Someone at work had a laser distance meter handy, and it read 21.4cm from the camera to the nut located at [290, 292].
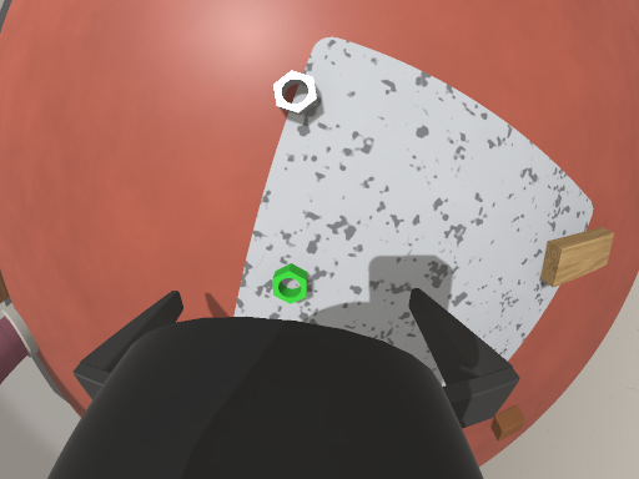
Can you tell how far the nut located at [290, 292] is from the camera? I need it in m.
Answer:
0.214 m
